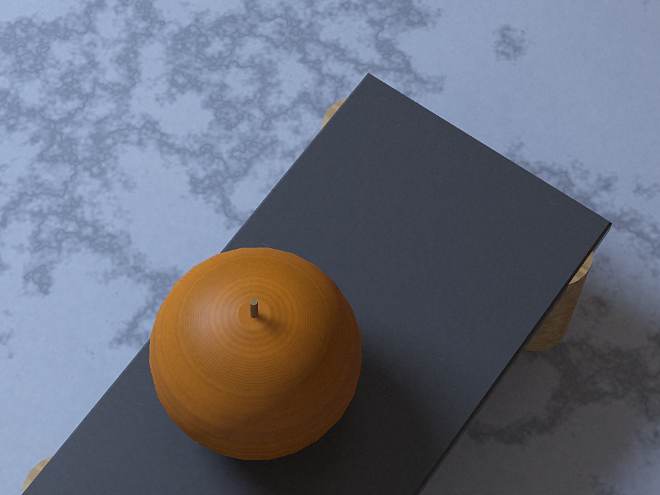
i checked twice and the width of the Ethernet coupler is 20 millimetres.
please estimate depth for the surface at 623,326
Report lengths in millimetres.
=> about 692 millimetres
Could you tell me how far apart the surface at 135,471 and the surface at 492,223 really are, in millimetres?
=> about 157 millimetres
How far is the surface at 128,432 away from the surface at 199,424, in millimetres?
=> about 51 millimetres
